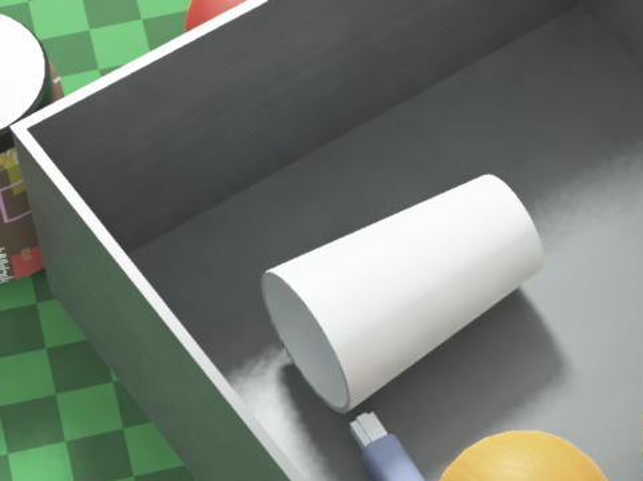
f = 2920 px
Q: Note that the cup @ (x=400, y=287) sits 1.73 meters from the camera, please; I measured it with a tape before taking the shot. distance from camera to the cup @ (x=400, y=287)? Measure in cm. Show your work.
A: Depth ≈ 173.0 cm, as given
There's nothing to calculate: the depth is 173.0 cm.
